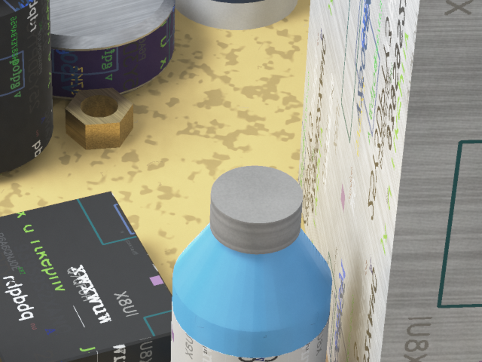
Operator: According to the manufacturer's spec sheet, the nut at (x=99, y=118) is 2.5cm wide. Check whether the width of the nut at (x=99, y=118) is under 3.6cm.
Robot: yes
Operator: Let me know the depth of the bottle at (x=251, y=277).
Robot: 54.9cm
